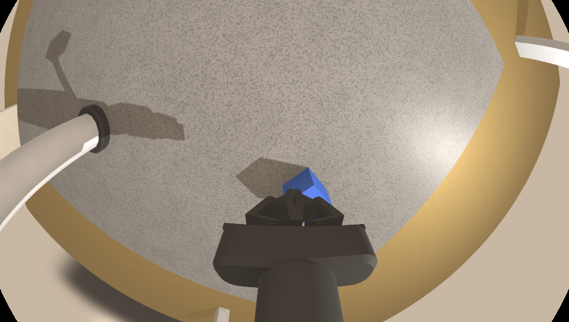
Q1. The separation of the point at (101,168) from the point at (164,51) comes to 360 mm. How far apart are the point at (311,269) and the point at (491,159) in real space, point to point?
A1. 3382 mm

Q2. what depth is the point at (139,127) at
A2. 322 mm

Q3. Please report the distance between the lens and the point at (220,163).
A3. 366 mm

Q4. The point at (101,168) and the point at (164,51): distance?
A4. 360 mm

